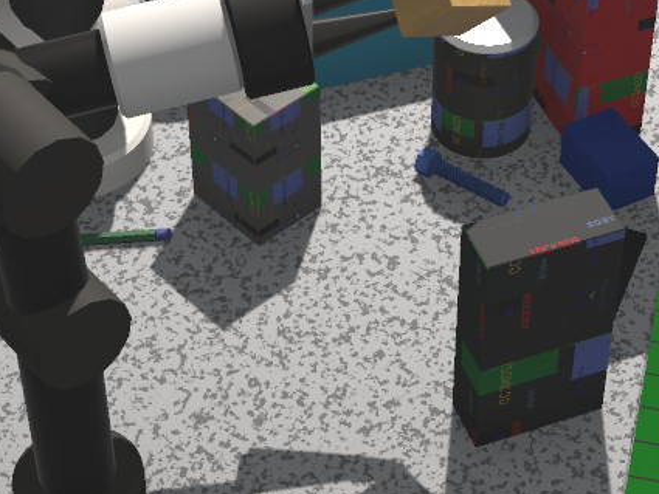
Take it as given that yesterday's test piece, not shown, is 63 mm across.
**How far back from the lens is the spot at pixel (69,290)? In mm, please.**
1072

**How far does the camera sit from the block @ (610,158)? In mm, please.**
1396

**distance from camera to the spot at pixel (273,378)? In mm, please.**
1311

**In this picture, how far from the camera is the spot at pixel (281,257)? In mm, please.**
1386

